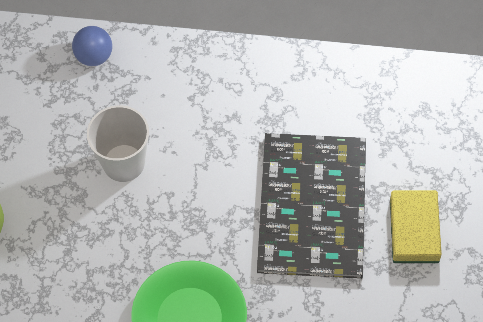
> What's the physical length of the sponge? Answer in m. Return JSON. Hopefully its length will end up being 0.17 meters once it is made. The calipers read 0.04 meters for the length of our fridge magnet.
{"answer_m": 0.1}
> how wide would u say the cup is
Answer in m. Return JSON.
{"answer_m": 0.08}
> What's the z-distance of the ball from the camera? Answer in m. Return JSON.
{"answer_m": 1.94}
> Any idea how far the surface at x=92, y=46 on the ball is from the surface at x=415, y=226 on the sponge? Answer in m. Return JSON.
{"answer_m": 0.51}
